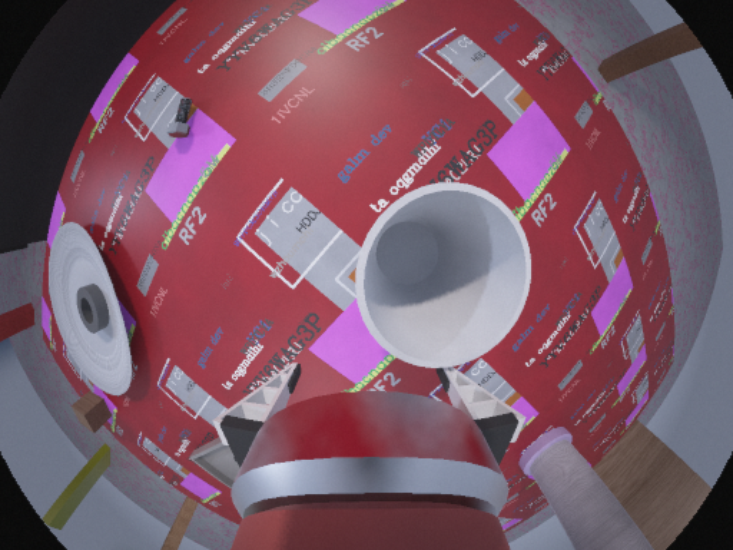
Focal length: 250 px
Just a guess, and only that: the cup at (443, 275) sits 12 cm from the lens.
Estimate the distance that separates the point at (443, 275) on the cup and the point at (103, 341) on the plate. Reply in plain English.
A string stretched from the point at (443, 275) on the cup to the point at (103, 341) on the plate would measure 39.6 cm.
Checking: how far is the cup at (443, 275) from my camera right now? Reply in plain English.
Measured from the camera, the cup at (443, 275) is 16.8 cm away.
